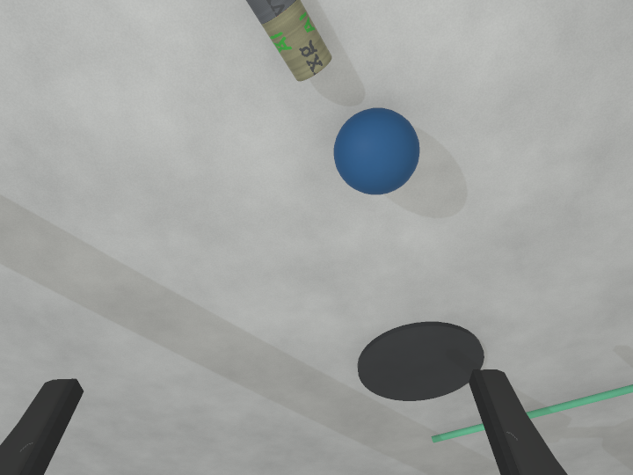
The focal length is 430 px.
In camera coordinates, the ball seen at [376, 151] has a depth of 18 cm.
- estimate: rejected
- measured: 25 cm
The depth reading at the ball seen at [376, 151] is 25 cm.
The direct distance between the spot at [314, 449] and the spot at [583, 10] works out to 56 cm.
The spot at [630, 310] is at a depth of 42 cm.
